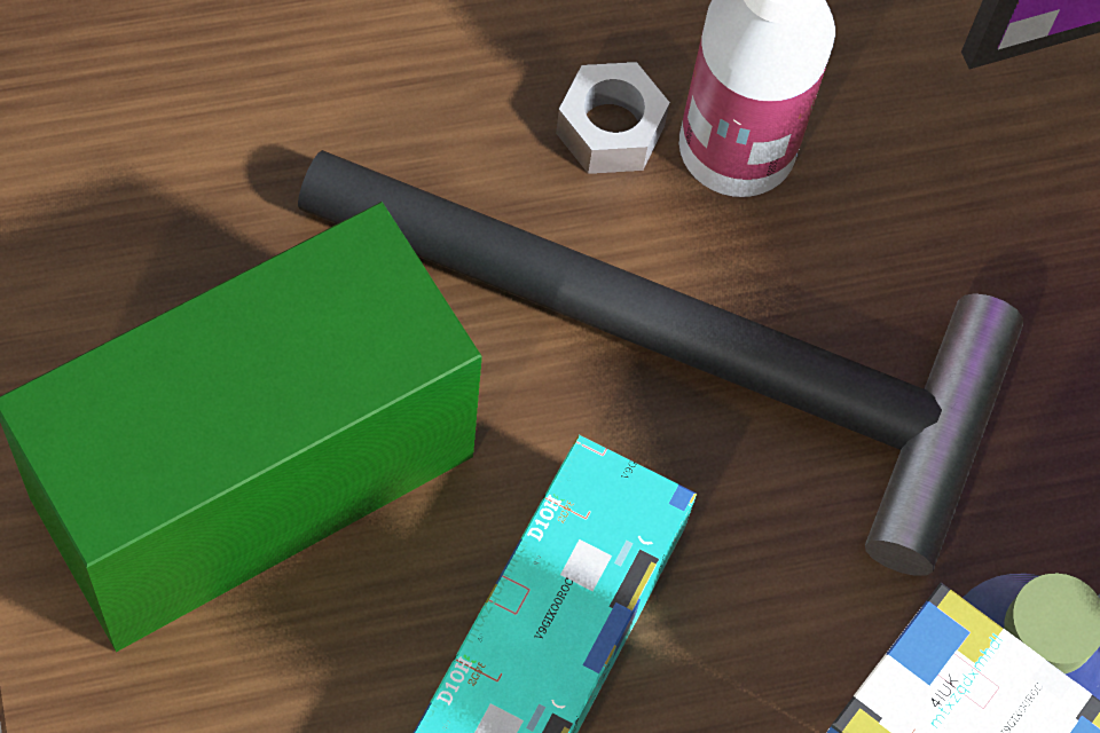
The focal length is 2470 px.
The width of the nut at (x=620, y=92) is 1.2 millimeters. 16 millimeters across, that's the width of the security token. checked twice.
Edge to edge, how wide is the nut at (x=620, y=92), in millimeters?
That 1.2 millimeters doesn't fit this picture. I'd estimate 40 millimeters.
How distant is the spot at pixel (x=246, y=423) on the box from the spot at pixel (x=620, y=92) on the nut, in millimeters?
244 millimeters
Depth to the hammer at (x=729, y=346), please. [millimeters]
940 millimeters
